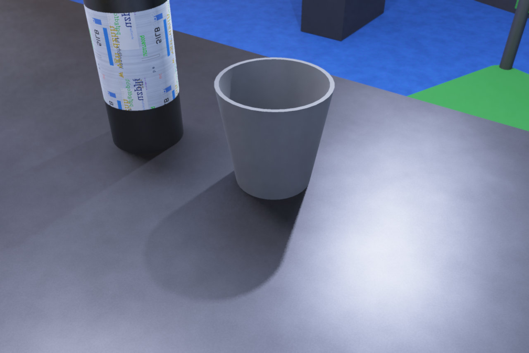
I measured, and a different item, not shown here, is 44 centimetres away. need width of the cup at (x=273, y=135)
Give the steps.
Distance ≈ 33.8 cm
Endpoints: (226, 138), (327, 114)
Apparent size = √((327 - 226)² + (138 - 114)²) = 104 px
Focal length ≈ 510 px
Physical size = distance × apparent size / focal length = 33.8 × 104 / 510 = 6.9 cm
